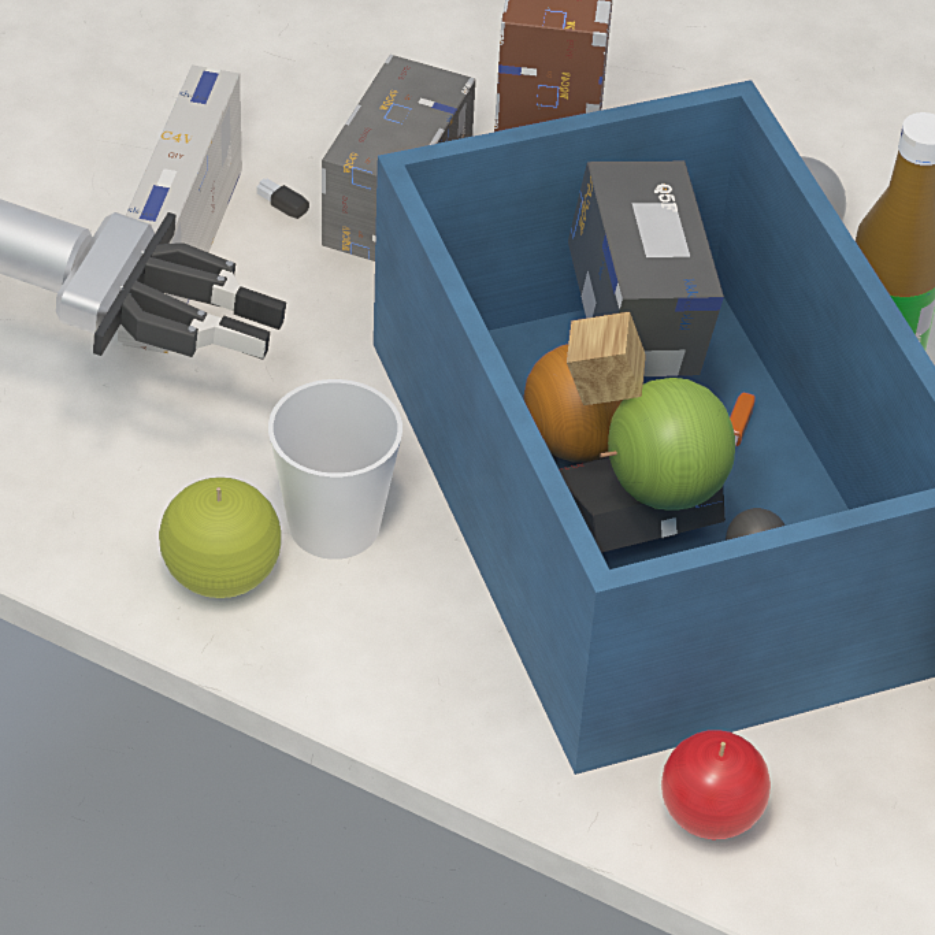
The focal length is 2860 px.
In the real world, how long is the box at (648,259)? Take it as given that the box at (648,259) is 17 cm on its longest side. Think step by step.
Physical size = 17.0 cm (given)
No estimate is needed, so the answer is 17.0 cm.
